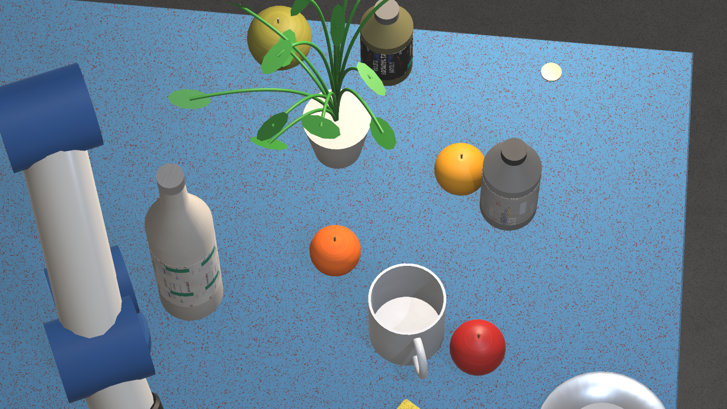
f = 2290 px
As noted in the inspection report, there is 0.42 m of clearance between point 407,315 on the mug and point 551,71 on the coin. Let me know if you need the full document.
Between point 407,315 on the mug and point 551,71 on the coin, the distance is 0.42 m.
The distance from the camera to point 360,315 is 3.01 m.
